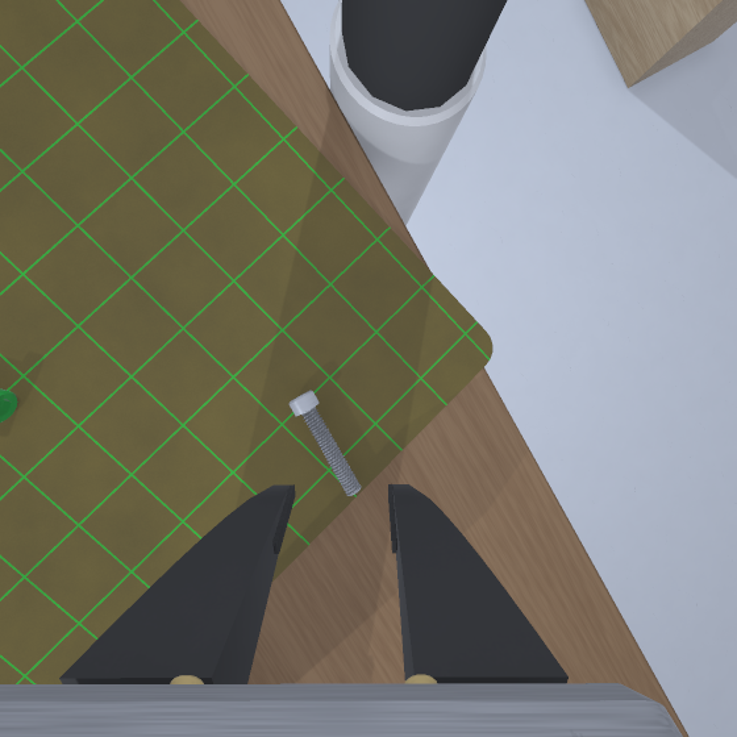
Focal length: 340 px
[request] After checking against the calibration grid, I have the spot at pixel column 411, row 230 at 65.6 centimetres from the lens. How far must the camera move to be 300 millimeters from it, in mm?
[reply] 356 millimeters.
